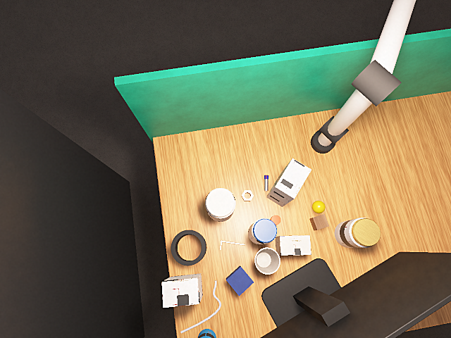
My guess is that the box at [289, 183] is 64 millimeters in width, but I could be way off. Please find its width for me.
62 millimeters
